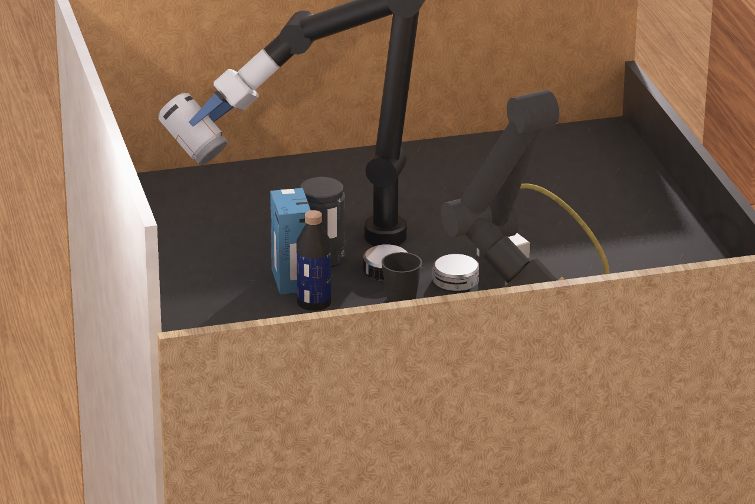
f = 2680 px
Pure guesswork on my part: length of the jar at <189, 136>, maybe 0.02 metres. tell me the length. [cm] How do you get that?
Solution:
Distance ≈ 498.4 cm
Endpoints: (169, 101), (216, 156)
Apparent span = √((216 − 169)² + (156 − 101)²) = 72 px
Real span = distance × apparent span / focal length = 498.4 × 72 / 2680 = 13.4 cm
